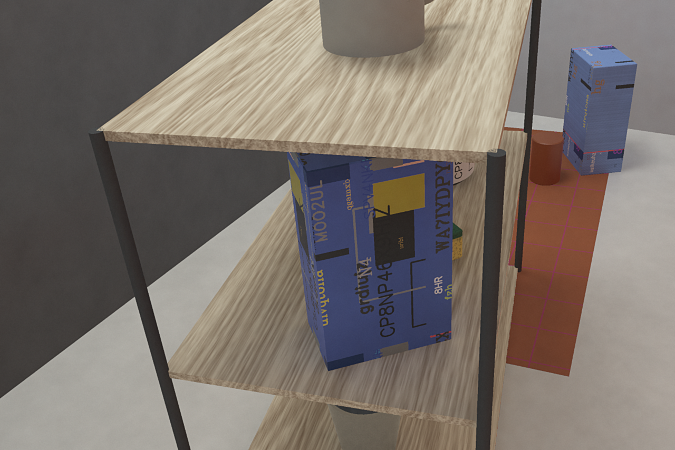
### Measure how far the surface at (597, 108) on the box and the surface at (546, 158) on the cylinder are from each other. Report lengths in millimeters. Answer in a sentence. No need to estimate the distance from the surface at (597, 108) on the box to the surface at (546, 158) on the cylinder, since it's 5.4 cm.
The surface at (597, 108) on the box and the surface at (546, 158) on the cylinder are 54 mm apart.

